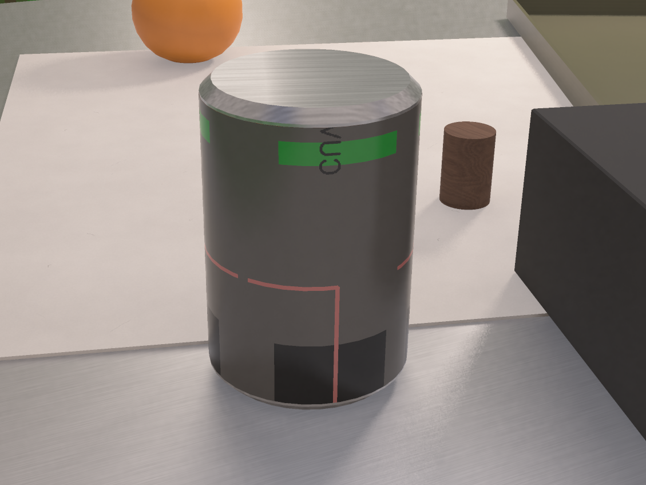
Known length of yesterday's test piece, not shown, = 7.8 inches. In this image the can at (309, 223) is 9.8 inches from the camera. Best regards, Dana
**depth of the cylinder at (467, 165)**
15.2 inches

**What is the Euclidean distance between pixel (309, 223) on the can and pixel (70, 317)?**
4.1 inches

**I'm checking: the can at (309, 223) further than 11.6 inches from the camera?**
no

